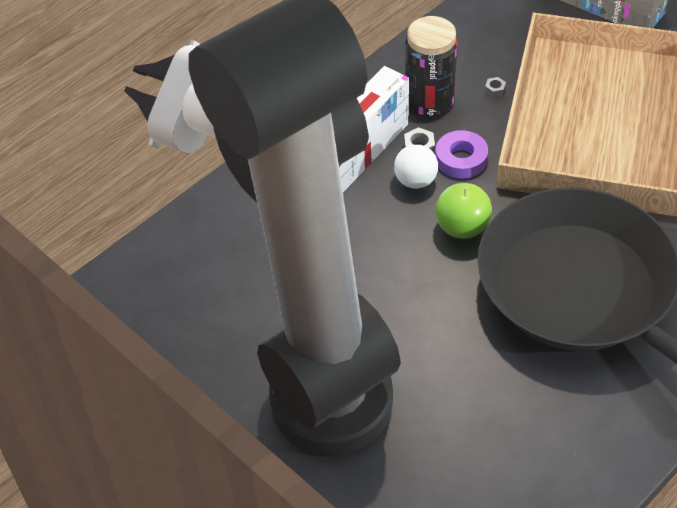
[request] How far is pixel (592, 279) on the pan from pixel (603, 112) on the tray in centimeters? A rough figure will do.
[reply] 29
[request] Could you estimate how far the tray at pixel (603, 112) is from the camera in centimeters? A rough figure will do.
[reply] 173
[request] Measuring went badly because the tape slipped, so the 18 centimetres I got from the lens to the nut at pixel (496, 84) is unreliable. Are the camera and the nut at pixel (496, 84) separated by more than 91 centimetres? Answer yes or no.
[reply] yes
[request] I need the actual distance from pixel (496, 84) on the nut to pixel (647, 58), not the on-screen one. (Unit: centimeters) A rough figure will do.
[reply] 22
